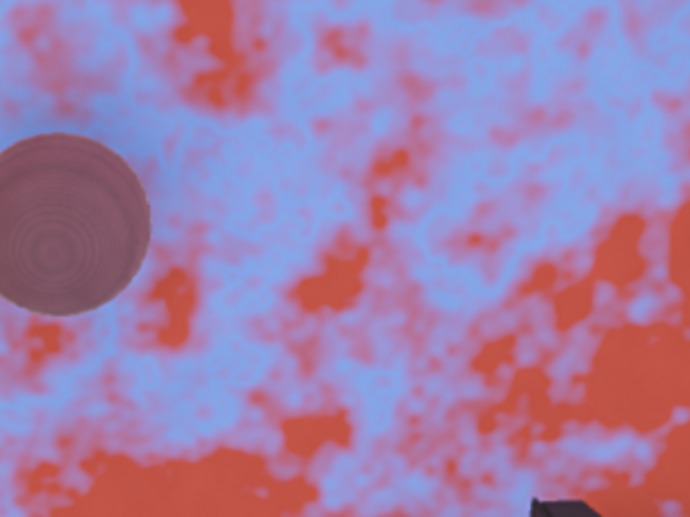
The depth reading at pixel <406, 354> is 28.4 centimetres.
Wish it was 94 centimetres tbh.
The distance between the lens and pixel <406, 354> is 28.4 centimetres.
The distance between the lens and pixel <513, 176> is 27.4 centimetres.
